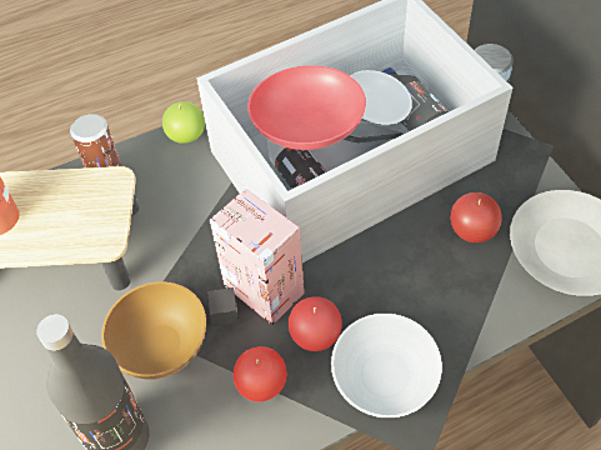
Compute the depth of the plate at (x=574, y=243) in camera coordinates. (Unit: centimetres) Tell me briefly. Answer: The distance between the lens and the plate at (x=574, y=243) is 119.4 centimetres.
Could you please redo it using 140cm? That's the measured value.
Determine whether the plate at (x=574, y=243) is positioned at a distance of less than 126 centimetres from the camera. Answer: No
